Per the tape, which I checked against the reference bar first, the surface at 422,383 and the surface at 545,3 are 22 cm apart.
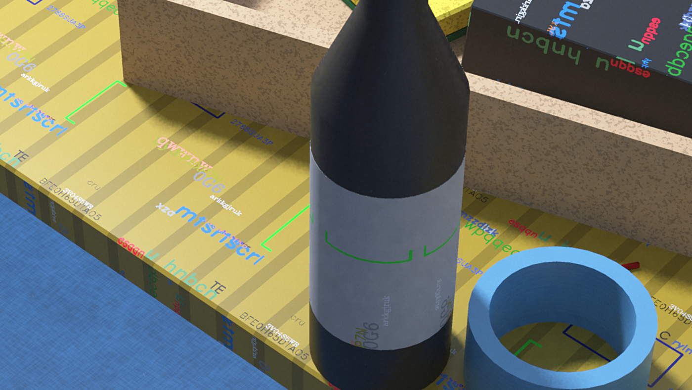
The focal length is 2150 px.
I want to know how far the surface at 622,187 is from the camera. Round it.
Relative to the camera, the surface at 622,187 sits at a depth of 103 cm.

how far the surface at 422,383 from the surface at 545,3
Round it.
The straight-line distance between the surface at 422,383 and the surface at 545,3 is 22 cm.

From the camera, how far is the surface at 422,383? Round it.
In camera coordinates, the surface at 422,383 has a depth of 98 cm.

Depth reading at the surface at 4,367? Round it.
The range from the camera to the surface at 4,367 is 204 cm.

